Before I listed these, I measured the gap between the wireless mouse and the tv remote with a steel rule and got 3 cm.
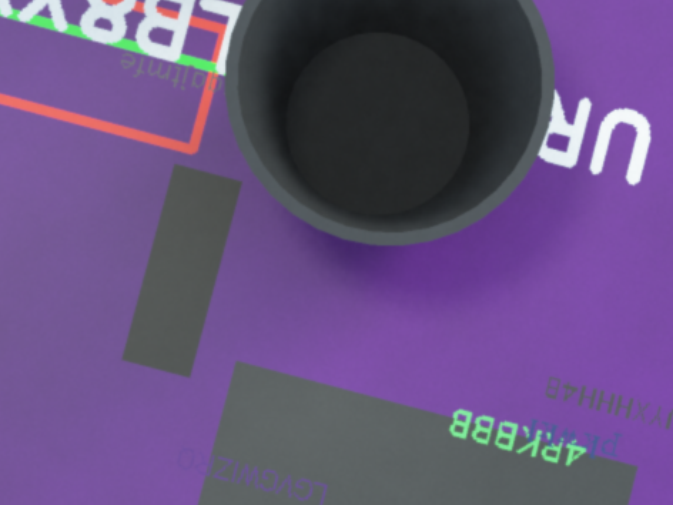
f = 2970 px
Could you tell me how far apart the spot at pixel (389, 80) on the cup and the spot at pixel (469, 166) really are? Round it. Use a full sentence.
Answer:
Measured in 3D, the distance from the spot at pixel (389, 80) on the cup to the spot at pixel (469, 166) is 4 cm.
